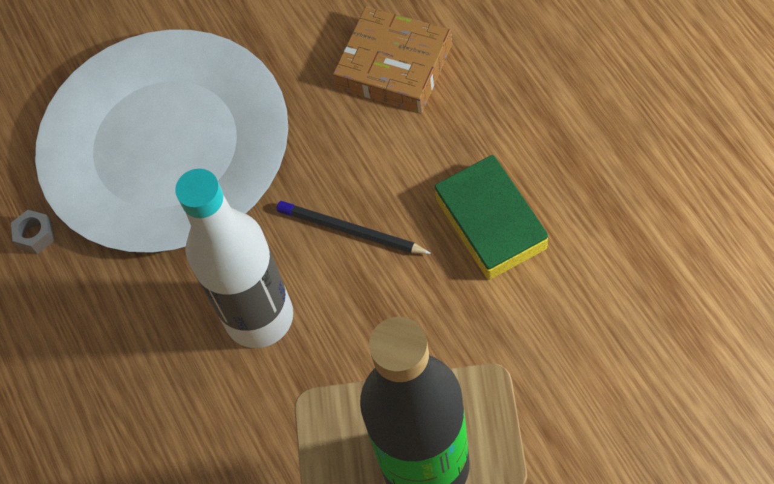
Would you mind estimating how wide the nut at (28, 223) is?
About 36 millimetres.
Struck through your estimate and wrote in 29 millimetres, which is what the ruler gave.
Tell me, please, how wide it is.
29 millimetres.
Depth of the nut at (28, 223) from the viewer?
About 882 millimetres.
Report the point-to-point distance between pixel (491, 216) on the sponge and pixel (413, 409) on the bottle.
About 308 millimetres.
